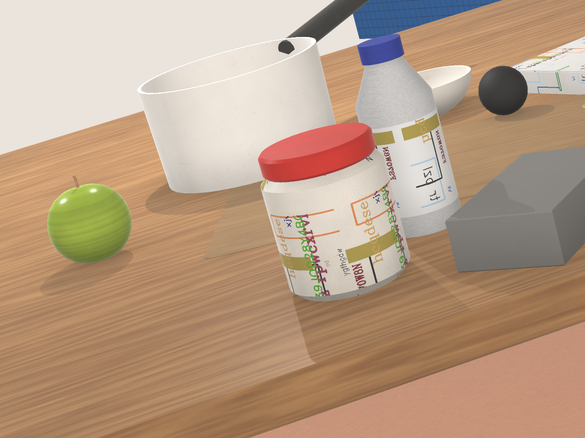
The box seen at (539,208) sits 87 cm from the camera.
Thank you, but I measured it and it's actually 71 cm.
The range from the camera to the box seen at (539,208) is 71 cm.
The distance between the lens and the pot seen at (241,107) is 103 cm.
